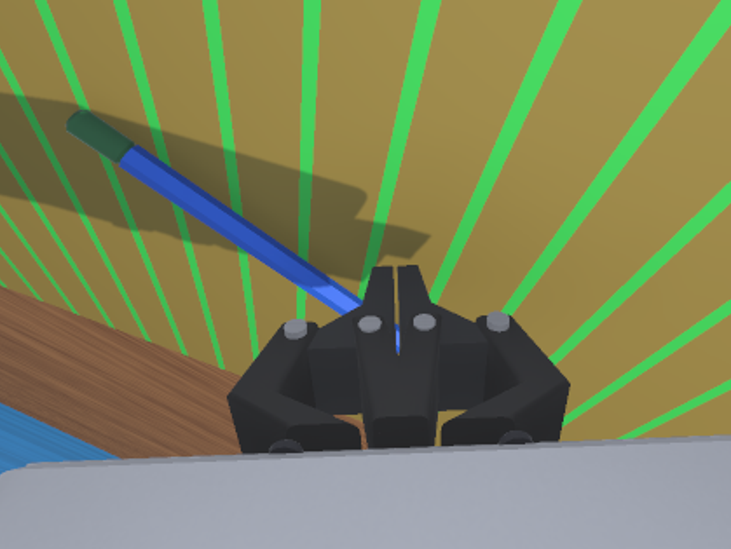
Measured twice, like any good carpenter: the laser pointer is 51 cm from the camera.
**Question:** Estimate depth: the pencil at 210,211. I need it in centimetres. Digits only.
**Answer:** 12.6

